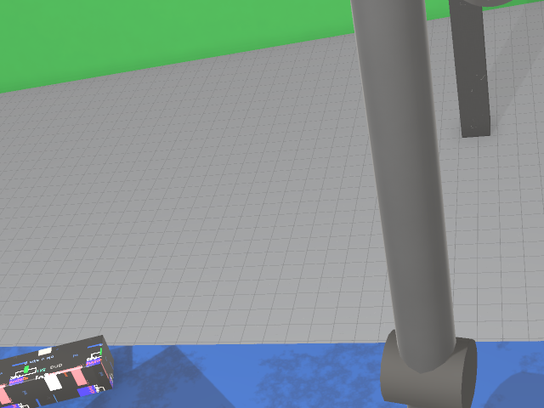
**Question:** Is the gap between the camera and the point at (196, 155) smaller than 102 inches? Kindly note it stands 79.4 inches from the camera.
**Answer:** Yep

